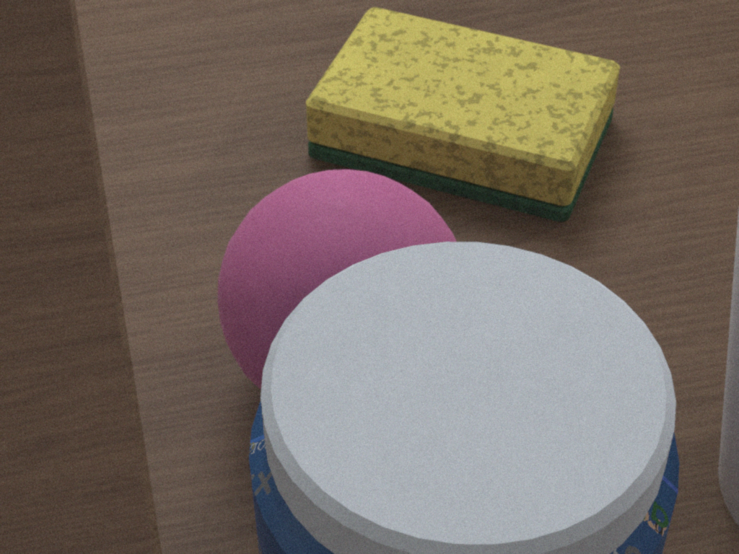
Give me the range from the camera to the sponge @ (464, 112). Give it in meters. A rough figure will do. roughly 0.45 meters
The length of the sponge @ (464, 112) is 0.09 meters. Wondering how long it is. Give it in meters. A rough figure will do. 0.09 meters
